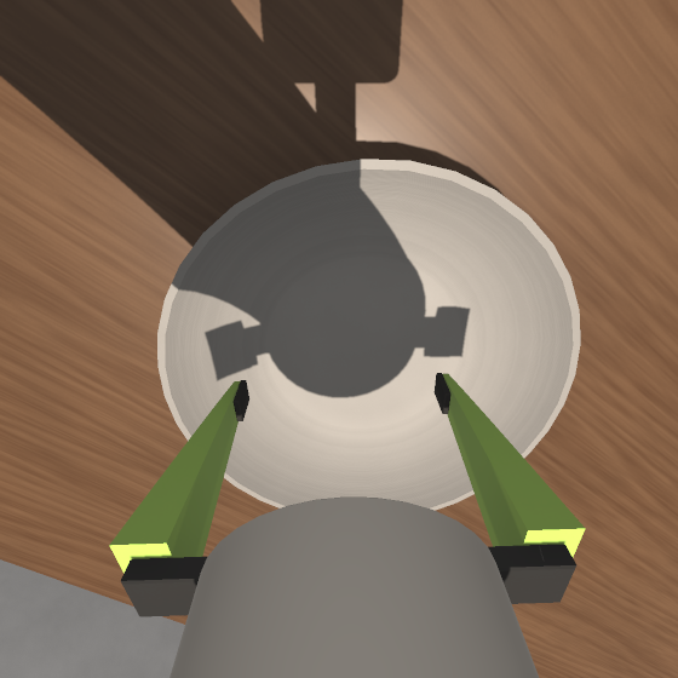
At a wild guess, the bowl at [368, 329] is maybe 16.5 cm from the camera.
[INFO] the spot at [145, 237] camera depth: 16.6 cm
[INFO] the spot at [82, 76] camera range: 13.9 cm
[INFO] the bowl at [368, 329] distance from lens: 18.4 cm
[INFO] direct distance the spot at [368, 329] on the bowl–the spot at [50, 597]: 53.1 cm
